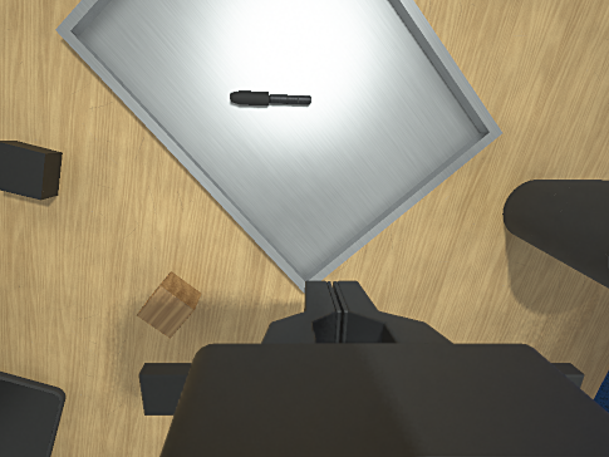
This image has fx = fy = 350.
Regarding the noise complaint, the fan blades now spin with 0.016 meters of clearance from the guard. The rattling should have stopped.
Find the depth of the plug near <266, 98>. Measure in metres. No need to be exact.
0.25 meters.
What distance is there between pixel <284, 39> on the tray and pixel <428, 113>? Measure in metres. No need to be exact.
0.12 meters.
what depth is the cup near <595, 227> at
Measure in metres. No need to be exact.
0.21 meters.
